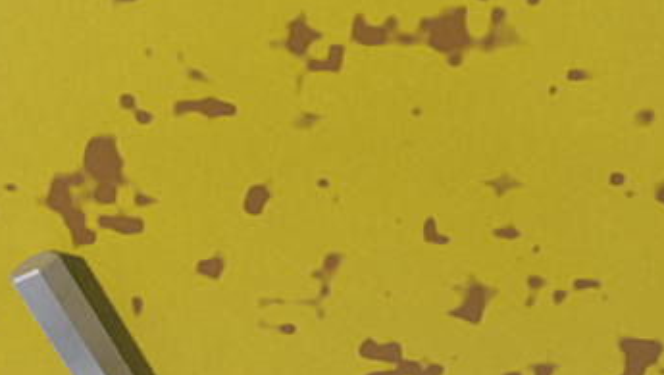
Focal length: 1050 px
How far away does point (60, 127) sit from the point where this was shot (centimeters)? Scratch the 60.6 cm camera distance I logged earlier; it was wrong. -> 14.2
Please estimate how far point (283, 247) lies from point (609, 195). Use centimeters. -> 4.6
